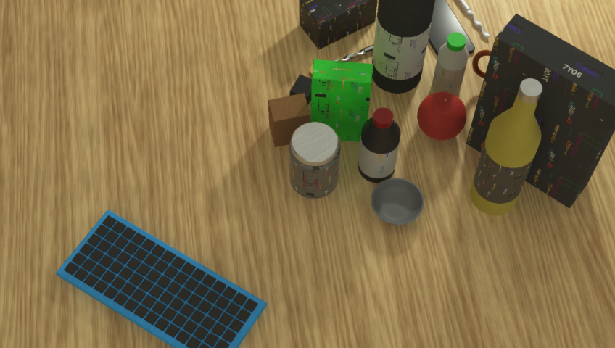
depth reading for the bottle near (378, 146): 151cm
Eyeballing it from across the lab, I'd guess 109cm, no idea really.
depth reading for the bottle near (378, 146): 151cm
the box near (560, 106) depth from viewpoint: 141cm
